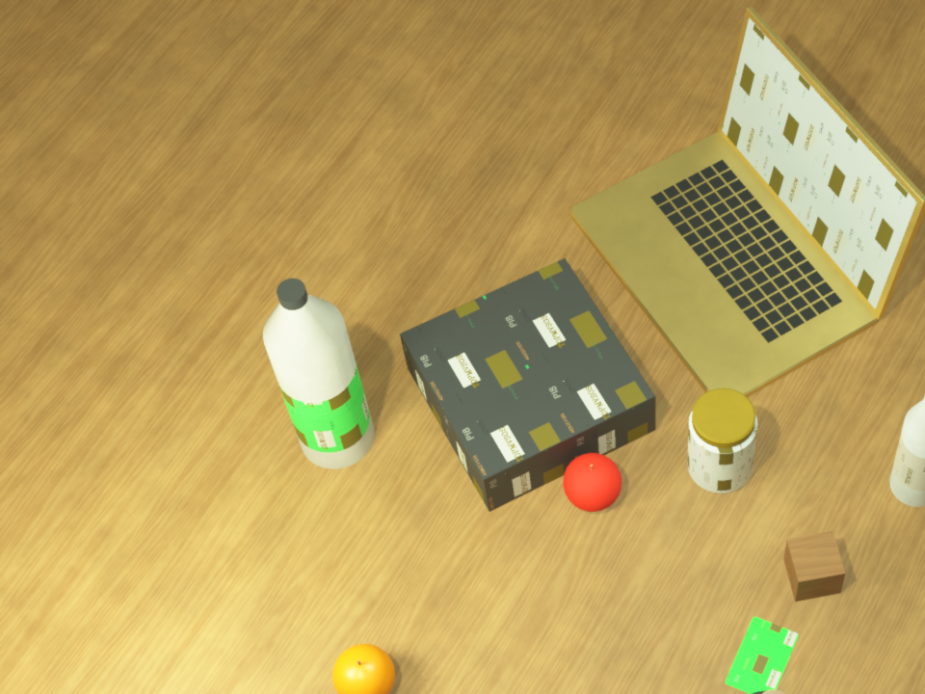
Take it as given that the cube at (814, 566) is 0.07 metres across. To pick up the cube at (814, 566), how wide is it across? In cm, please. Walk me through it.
Physical size = 7.0 cm (your figure)
So the width is 7.0 cm.
